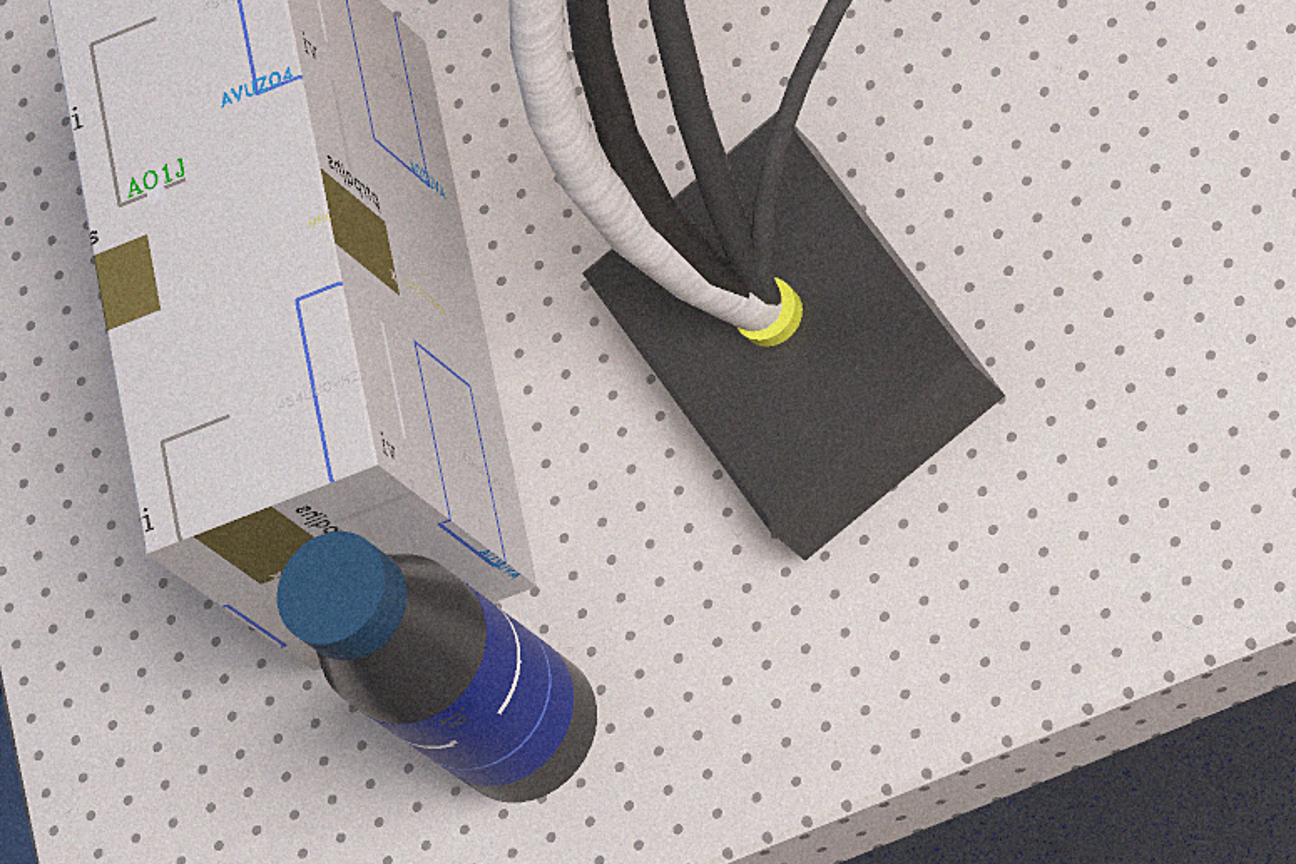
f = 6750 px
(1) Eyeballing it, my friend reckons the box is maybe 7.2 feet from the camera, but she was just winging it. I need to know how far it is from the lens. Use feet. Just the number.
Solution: 5.8
